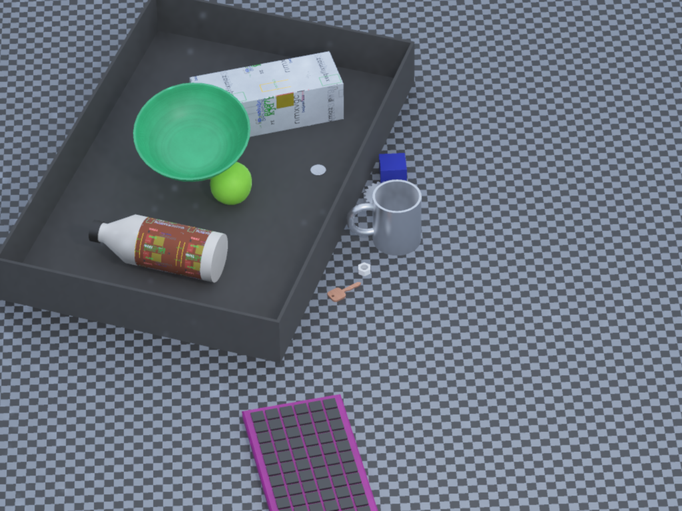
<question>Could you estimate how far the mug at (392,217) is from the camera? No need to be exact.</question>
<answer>3.9 m</answer>
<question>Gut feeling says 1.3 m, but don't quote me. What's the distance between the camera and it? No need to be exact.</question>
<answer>3.9 m</answer>
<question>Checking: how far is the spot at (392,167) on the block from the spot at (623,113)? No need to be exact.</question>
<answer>0.4 m</answer>
